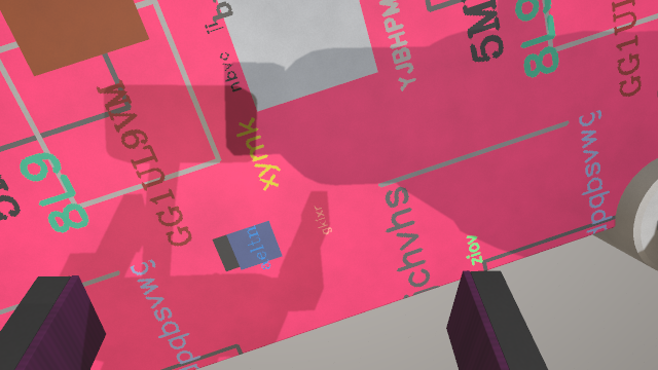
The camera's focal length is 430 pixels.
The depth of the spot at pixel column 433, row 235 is 30 centimetres.
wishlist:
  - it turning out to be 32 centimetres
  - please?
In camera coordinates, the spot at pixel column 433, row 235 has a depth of 30 centimetres.
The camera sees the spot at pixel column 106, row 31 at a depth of 24 centimetres.
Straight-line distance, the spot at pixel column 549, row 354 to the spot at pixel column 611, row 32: 146 centimetres.
